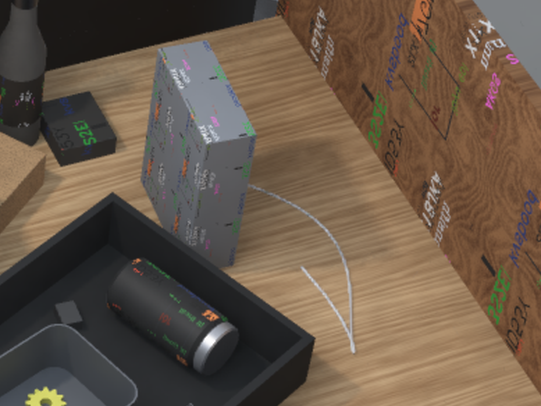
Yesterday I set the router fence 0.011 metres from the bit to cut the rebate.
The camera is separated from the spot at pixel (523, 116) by 2.64 metres.
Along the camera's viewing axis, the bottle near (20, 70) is 2.82 metres out.
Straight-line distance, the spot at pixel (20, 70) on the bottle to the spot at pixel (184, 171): 0.24 metres.
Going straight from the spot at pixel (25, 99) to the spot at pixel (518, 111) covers 0.59 metres.
